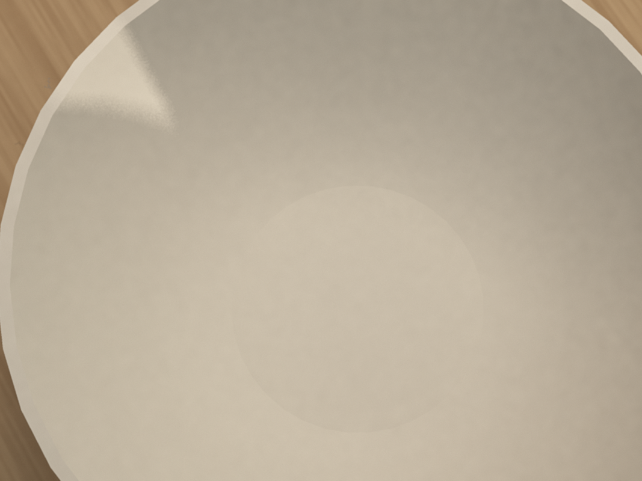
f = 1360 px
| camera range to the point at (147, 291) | 346 millimeters |
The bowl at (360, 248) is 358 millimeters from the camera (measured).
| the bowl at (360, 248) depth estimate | 358 millimeters |
